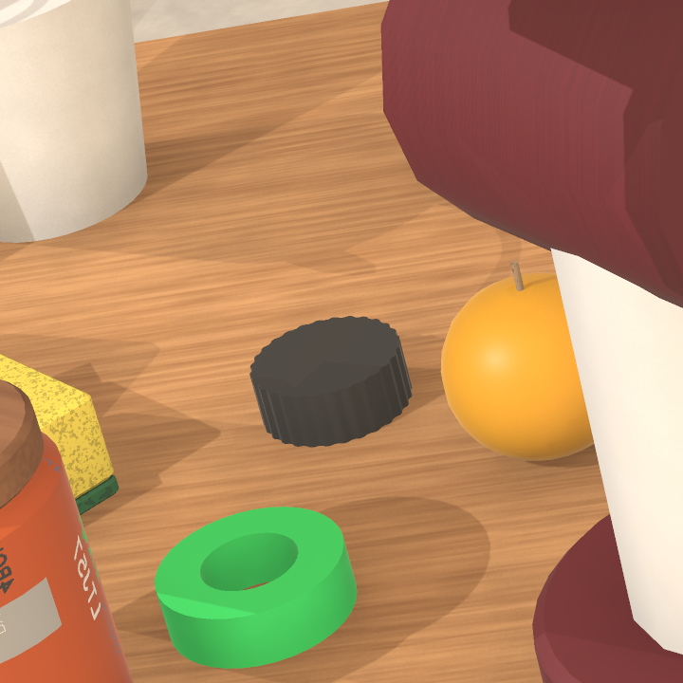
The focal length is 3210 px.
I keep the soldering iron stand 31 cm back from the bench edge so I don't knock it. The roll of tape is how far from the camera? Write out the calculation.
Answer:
Real span: about 6.1 cm
Edge pixels: (163, 616), (348, 559)
Apparent span = sqrt((348 - 163)^2 + (616 - 559)^2) = 194 px
Distance = focal length * real span / apparent span = 3210 * 6.1 / 194 = 100.9 cm
